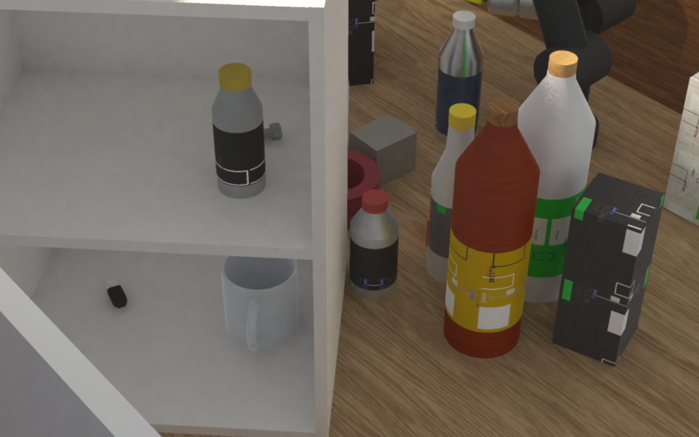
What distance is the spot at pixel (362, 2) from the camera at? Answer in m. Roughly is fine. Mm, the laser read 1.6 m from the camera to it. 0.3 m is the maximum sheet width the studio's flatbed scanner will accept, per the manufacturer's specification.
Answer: 1.6 m
